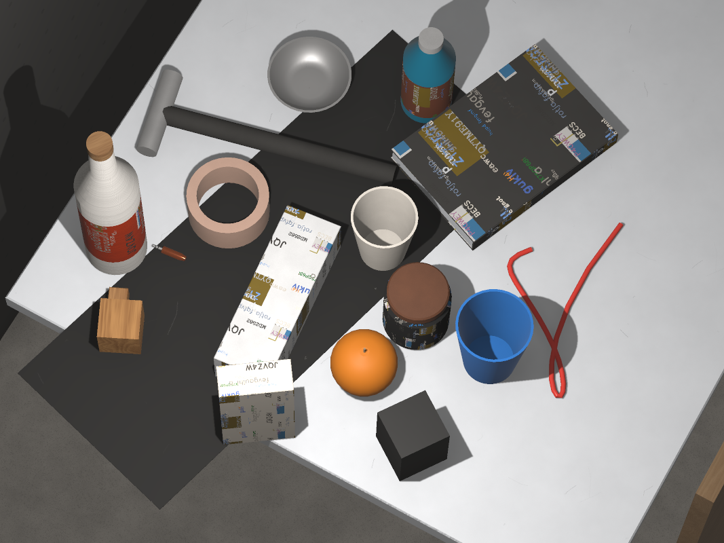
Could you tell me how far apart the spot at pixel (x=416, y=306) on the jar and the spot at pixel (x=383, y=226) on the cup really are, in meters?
0.17 metres
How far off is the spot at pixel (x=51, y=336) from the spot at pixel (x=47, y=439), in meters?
0.15 metres
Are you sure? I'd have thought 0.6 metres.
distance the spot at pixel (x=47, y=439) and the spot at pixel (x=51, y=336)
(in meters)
0.15 metres
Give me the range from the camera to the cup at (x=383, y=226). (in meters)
3.58 metres
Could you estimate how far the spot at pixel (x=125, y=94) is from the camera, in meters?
4.15 metres
